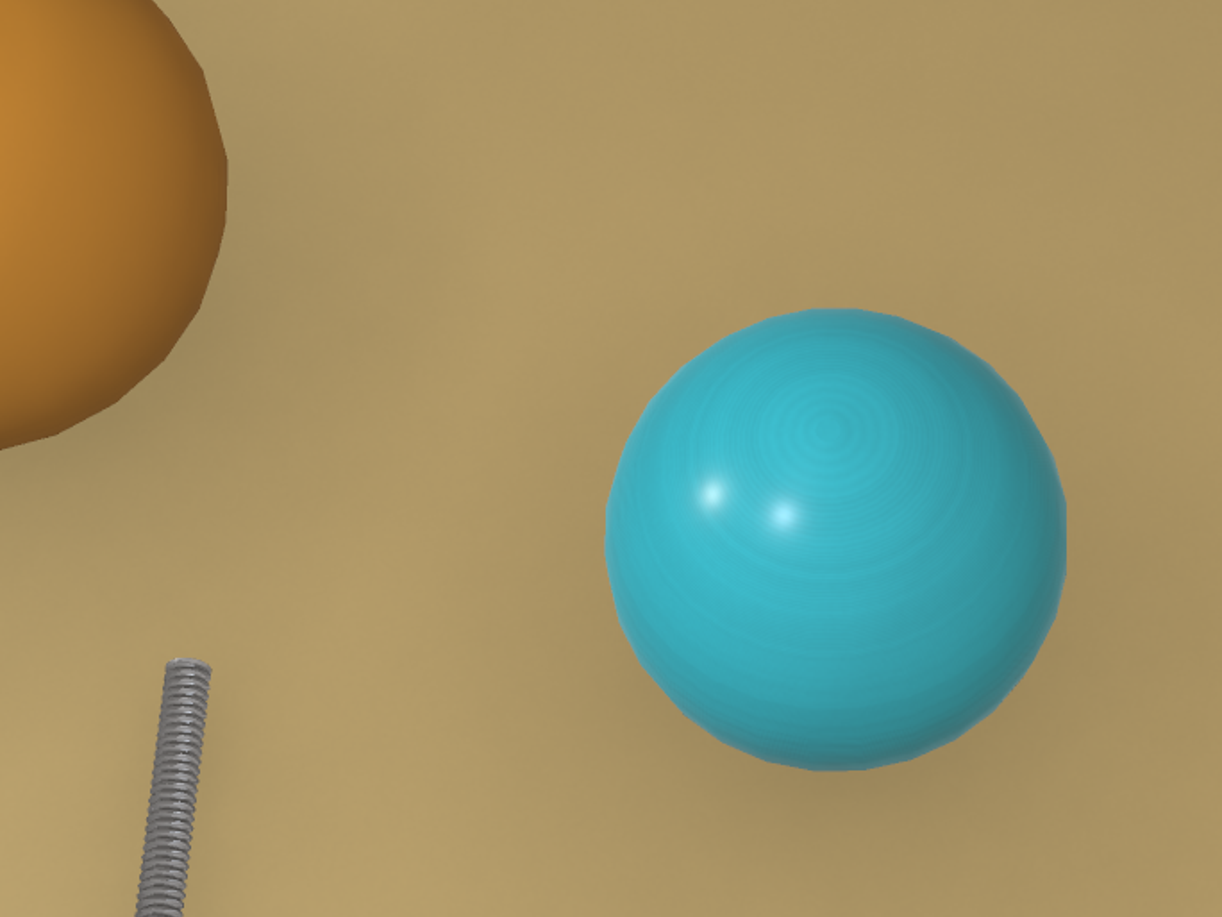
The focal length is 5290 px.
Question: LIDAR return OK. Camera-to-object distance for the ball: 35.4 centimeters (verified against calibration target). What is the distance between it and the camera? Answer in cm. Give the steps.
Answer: Depth ≈ 35.4 cm (as stated)
No estimate is needed, so the answer is 35.4 cm.
